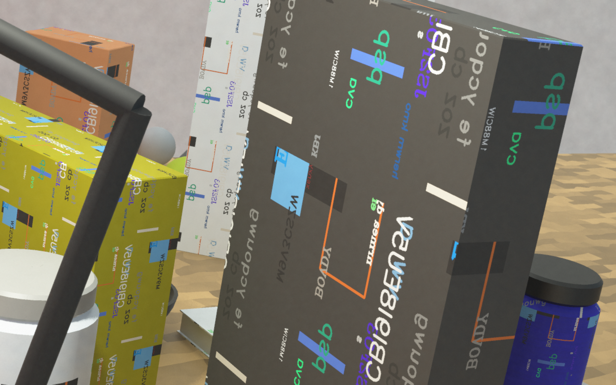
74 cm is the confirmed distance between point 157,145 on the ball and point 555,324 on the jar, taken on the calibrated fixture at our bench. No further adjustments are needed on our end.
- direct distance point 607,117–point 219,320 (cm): 318
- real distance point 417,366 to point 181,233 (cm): 54
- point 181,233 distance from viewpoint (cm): 111
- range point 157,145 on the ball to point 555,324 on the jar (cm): 74
